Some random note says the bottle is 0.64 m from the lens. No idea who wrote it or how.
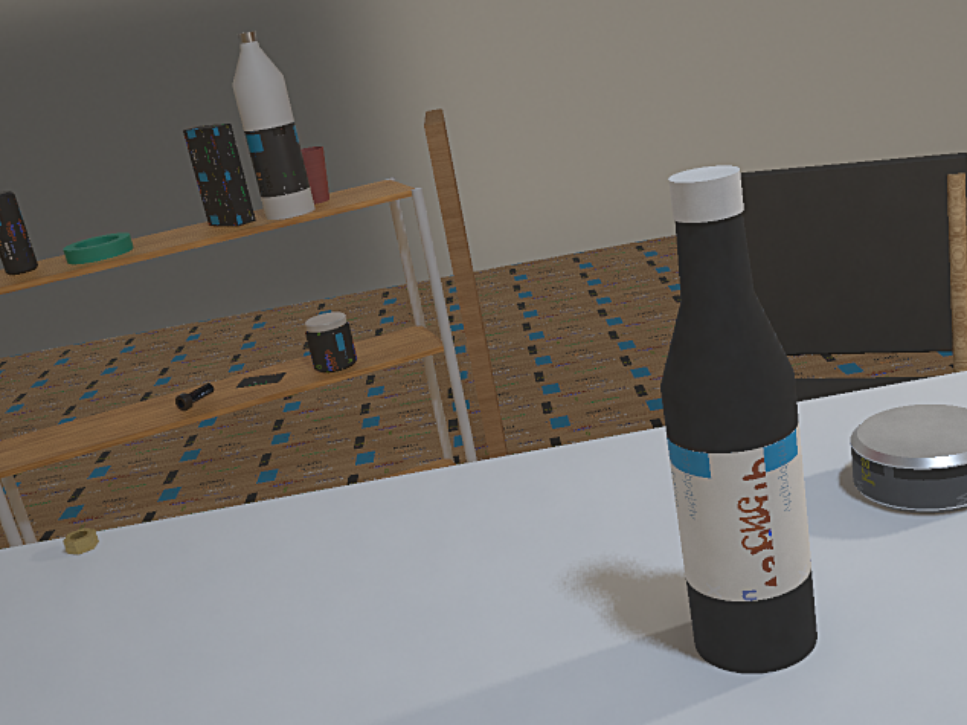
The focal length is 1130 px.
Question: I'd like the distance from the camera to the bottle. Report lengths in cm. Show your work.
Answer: Physical size ≈ 23.4 cm
Edge pixels: (700, 169), (763, 672)
Size in the image = √((763 - 700)² + (672 - 169)²) = 507 px
Depth = focal length · physical size / size in the image = 1130 · 23.4 / 507 = 52.2 cm
